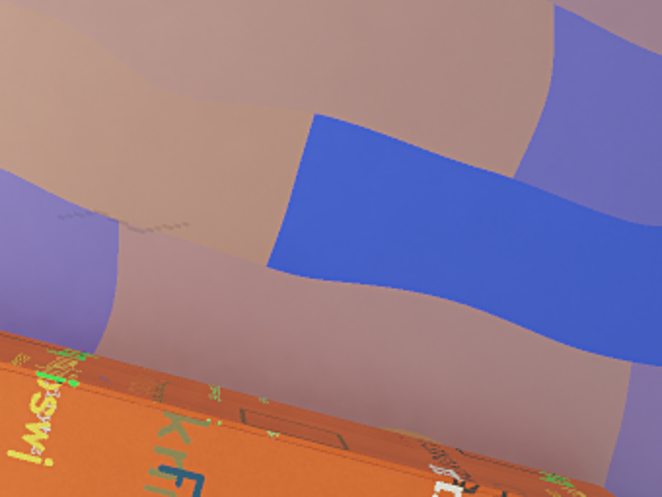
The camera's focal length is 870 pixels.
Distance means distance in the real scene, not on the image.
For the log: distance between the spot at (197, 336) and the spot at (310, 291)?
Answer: approx 1 in
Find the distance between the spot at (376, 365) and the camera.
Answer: It's 7.5 in away.
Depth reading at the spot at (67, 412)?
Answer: Somewhere near 5.9 in.
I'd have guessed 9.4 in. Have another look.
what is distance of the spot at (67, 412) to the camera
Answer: 5.9 in, roughly.
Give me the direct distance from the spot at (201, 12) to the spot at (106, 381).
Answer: Straight line: 3.1 in.
